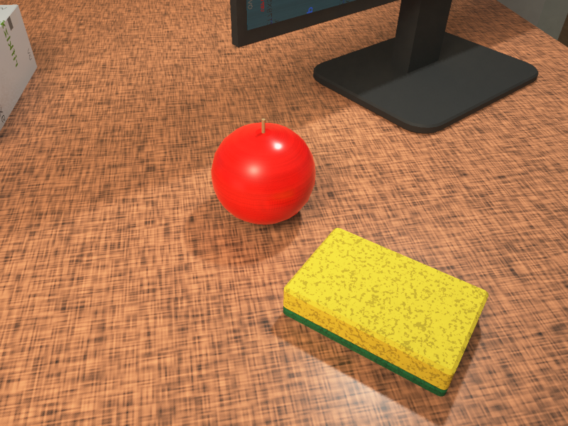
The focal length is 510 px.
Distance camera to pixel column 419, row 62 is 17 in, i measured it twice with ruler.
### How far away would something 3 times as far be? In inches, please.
51 in

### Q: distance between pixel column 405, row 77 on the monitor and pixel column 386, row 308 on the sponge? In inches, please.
10.1 in

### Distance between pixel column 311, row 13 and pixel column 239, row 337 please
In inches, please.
7.9 in

